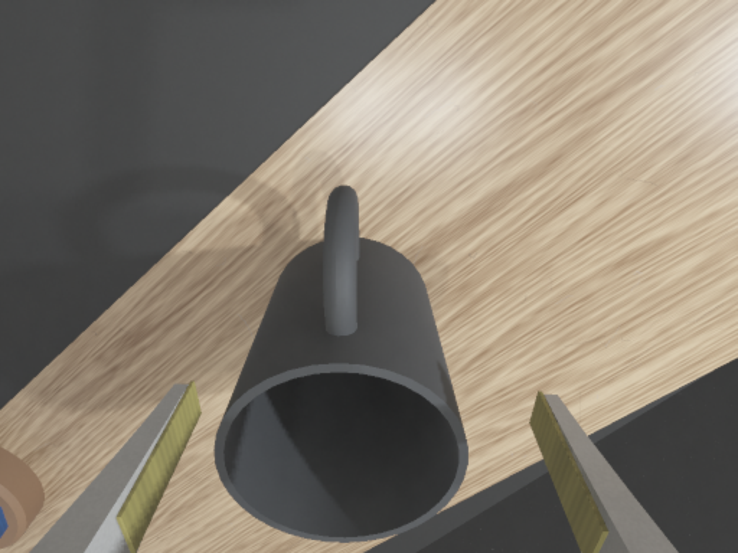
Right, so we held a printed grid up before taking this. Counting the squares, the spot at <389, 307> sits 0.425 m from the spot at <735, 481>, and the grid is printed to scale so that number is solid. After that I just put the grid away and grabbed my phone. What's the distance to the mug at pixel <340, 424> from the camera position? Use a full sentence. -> Seen from the camera, the mug at pixel <340, 424> lies at a depth of 0.155 m.
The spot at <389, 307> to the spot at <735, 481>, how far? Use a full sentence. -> A string stretched from the spot at <389, 307> to the spot at <735, 481> would measure 0.425 m.
